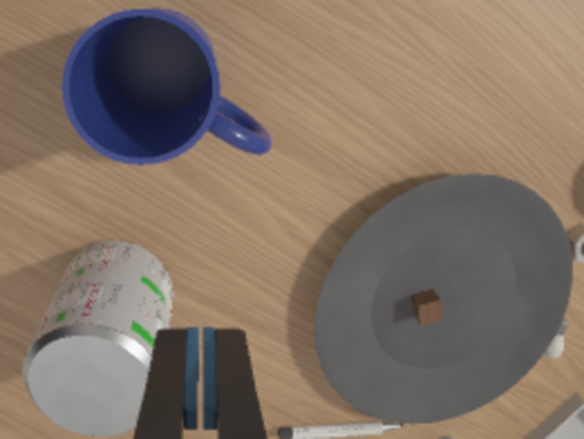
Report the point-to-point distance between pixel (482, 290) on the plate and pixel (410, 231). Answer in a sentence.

Taking depth into account, pixel (482, 290) on the plate and pixel (410, 231) are 0.082 m apart.

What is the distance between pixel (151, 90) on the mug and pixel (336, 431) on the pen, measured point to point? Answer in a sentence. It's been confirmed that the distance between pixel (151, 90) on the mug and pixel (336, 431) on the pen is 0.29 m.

The segment joining pixel (151, 90) on the mug and pixel (336, 431) on the pen has a length of 0.29 m.

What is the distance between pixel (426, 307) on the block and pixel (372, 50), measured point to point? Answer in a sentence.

Pixel (426, 307) on the block and pixel (372, 50) are 0.174 m apart.

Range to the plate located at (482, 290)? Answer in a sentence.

The range from the camera to the plate located at (482, 290) is 0.404 m.

